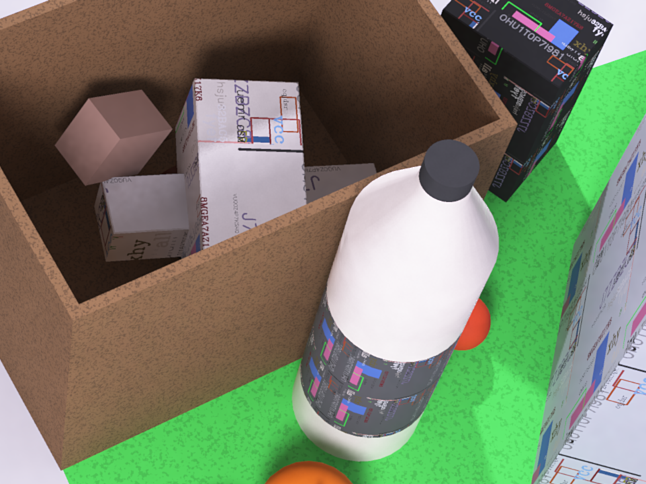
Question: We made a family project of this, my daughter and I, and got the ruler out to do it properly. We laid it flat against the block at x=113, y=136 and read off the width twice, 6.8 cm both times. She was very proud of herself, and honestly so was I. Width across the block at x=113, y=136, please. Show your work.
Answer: True size ≈ 6.8 cm (as stated)
No estimate is needed, so the answer is 6.8 cm.
